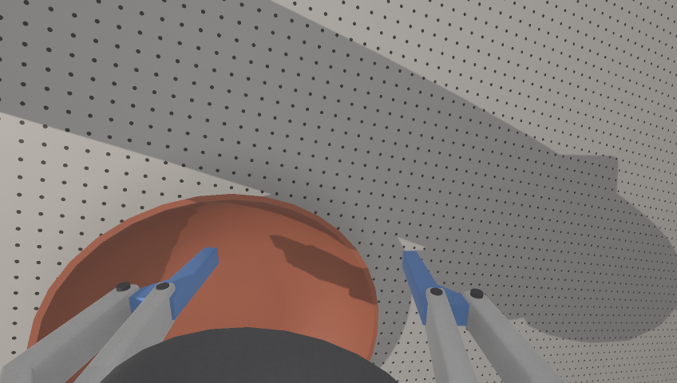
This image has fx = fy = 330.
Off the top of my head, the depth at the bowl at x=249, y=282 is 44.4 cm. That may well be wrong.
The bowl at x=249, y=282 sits 22 cm from the camera.
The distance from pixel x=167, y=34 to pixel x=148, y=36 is 0.9 cm.
